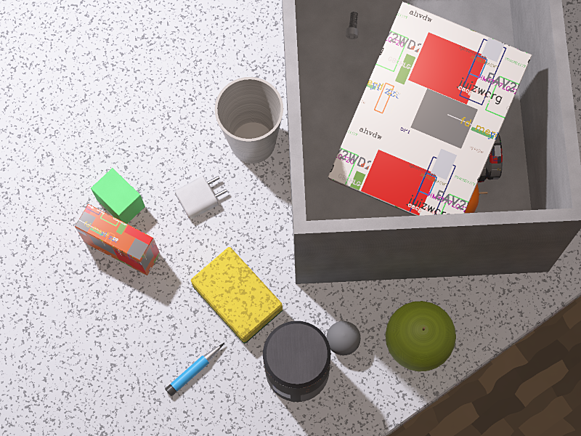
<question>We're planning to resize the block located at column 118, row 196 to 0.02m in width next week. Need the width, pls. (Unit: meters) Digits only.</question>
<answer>0.04</answer>
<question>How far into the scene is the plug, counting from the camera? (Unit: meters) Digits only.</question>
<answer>1.55</answer>
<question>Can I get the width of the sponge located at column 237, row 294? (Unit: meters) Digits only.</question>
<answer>0.06</answer>
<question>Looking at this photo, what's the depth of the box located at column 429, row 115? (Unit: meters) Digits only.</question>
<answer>1.41</answer>
